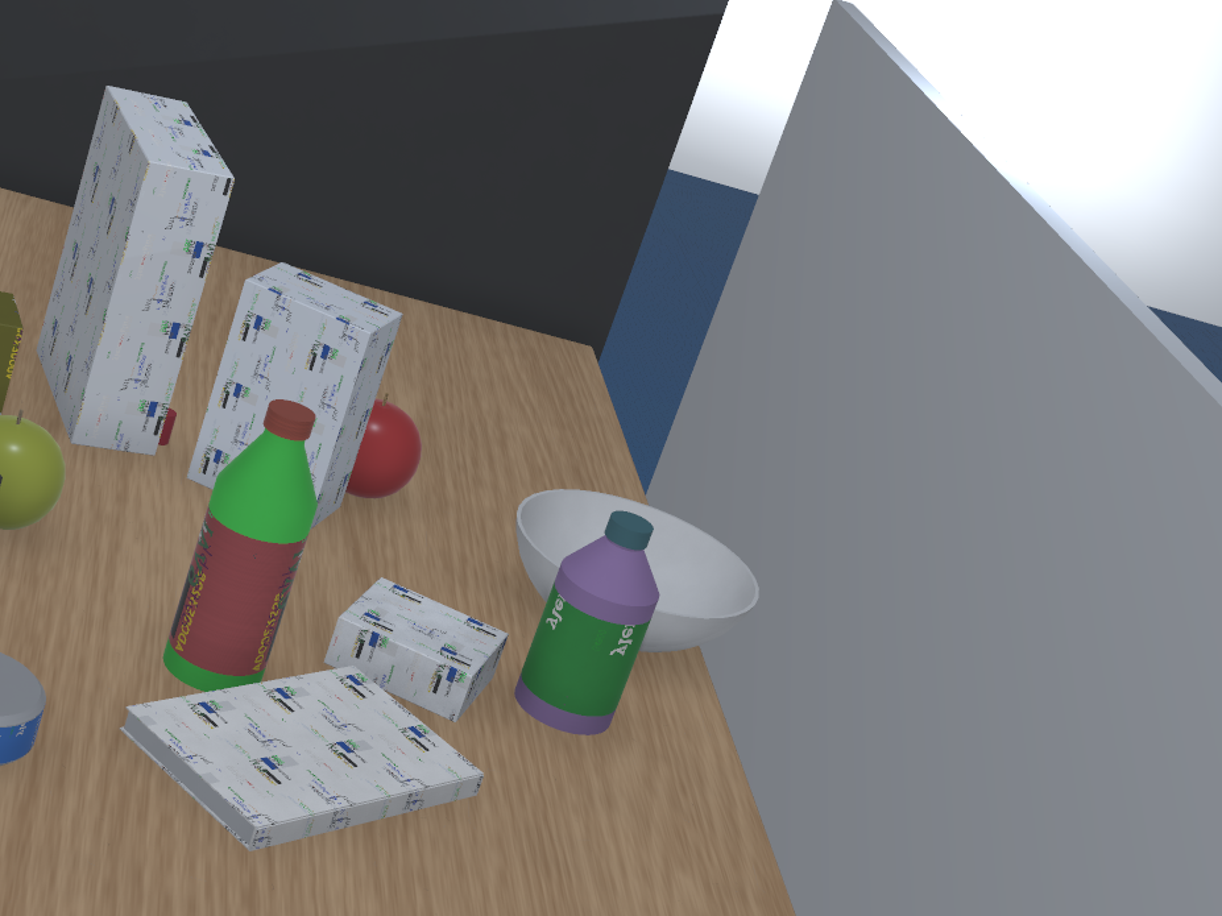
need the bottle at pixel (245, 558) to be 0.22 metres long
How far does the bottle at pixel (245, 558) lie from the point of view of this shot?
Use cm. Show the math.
Real span ≈ 19.4 cm
Opposite edges: (204, 691), (295, 402)
Apparent span = √((295 − 204)² + (691 − 402)²) = 303 px
Focal length ≈ 2390 px
Distance = focal length × real span ÷ apparent span = 2390 × 19.4 ÷ 303 = 153.0 cm
